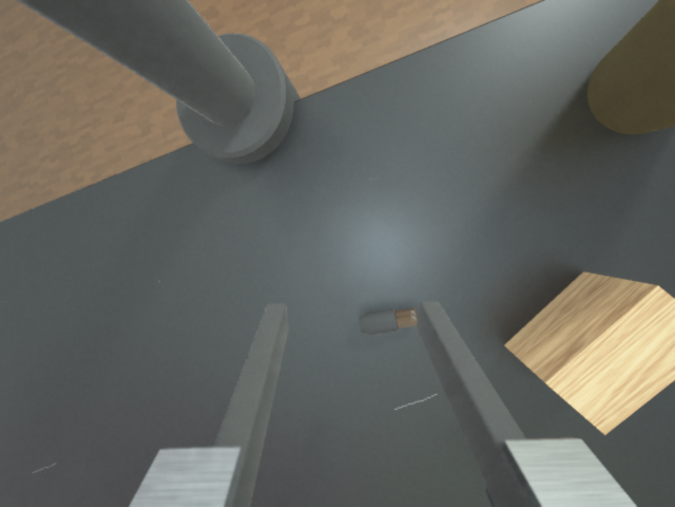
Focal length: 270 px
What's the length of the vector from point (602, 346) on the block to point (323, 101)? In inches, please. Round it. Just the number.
9

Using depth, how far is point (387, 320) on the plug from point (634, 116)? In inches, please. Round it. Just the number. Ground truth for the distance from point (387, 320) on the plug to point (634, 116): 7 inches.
7

